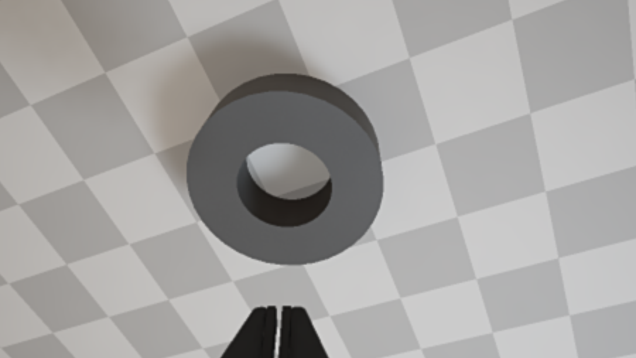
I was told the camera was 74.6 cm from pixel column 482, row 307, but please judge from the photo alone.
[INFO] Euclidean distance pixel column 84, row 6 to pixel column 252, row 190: 8.1 cm
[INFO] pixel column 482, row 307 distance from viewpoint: 20.4 cm
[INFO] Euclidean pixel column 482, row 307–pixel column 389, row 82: 10.8 cm
